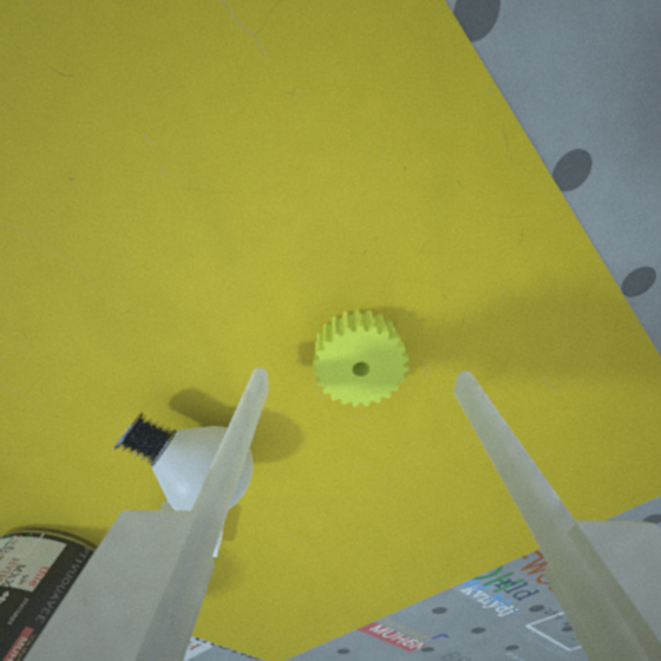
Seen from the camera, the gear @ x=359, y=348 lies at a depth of 0.11 m.
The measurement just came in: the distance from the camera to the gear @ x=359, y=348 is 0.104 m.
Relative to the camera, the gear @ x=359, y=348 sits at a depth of 0.104 m.
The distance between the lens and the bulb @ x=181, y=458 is 0.113 m.
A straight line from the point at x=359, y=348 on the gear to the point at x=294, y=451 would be 0.076 m long.
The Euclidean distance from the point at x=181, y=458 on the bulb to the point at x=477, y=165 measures 0.146 m.
